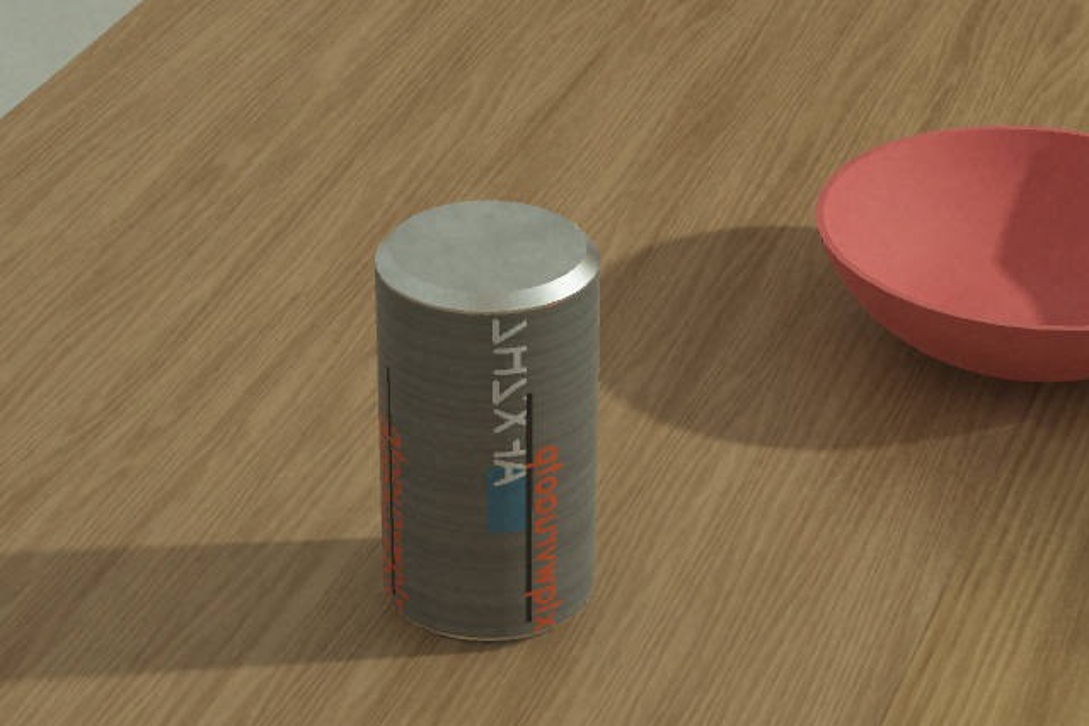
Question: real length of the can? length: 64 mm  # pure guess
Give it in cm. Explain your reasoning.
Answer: Distance ≈ 91.8 cm
Opposite edges: (487, 200), (487, 643)
Size in the image = 643 - 200 = 443 px
Focal length ≈ 3050 px
Actual size = distance × size in the image / focal length = 91.8 × 443 / 3050 = 13.3 cm
